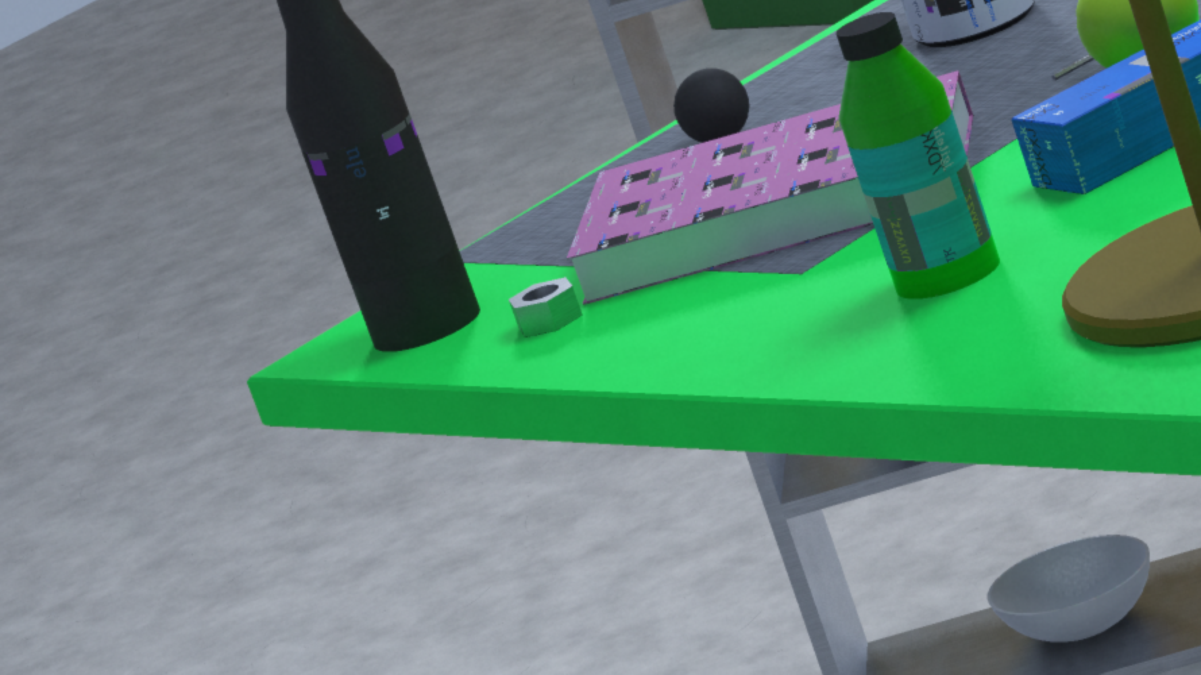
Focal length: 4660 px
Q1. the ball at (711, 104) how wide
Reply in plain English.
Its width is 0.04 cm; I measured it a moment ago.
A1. About 0.04 m, going by the photo. Is 0.04 cm a typo?

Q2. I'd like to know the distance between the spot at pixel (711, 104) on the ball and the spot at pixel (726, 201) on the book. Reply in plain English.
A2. Around 0.19 m, point to point.

